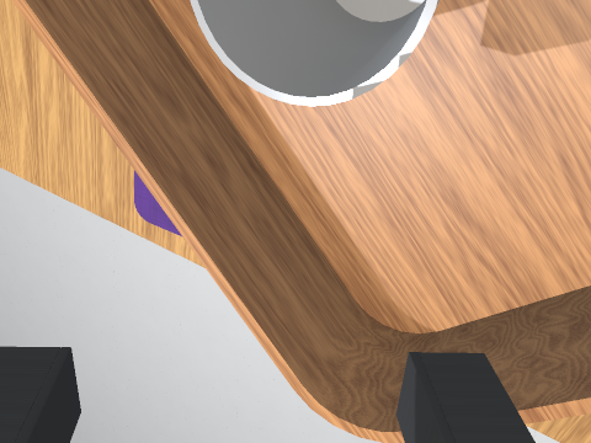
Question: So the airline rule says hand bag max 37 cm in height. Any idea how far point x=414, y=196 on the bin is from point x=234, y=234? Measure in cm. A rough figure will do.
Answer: approximately 9 cm

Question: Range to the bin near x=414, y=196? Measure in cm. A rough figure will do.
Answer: approximately 27 cm

